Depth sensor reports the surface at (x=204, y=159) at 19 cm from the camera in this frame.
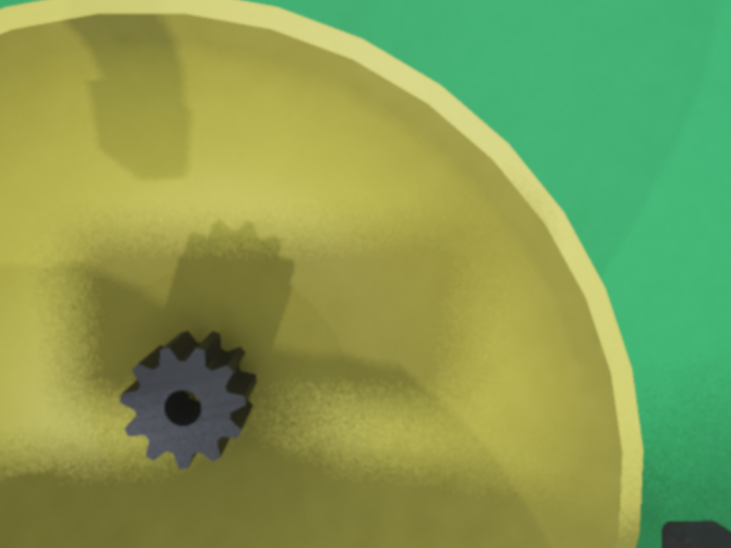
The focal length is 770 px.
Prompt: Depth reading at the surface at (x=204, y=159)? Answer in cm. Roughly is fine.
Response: 19 cm.

